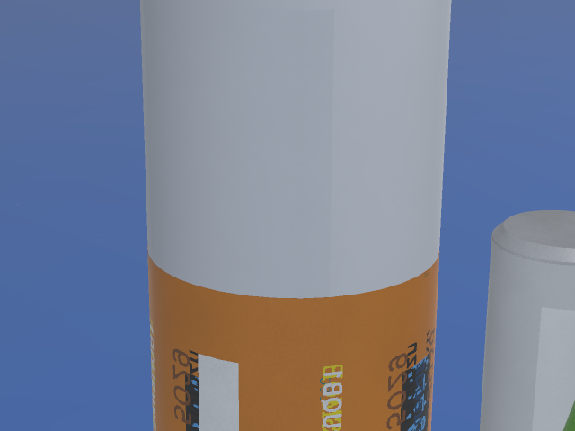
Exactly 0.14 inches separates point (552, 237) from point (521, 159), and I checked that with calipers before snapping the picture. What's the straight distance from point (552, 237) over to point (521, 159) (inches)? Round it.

I think there's been a mix-up: it looks like 25 inches, not 0.14 inches.

